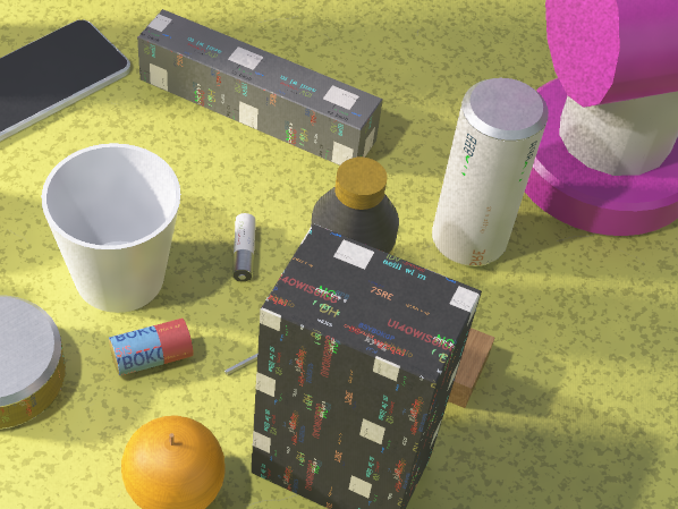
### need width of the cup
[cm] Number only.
8.2

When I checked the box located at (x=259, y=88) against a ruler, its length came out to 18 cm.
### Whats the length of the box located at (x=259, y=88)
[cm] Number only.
18

